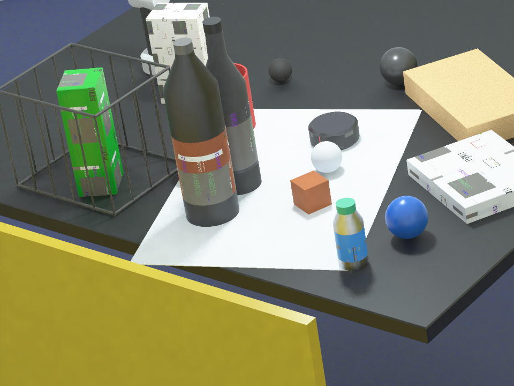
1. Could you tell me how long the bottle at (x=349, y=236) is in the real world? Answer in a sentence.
The true length of the bottle at (x=349, y=236), not its pixel size, is 0.12 meters.
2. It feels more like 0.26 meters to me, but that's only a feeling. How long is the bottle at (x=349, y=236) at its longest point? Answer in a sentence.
The span of the bottle at (x=349, y=236) along its longest direction is 0.12 meters.
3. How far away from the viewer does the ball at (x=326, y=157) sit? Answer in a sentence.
Along the camera's viewing axis, the ball at (x=326, y=157) is 3.49 meters out.
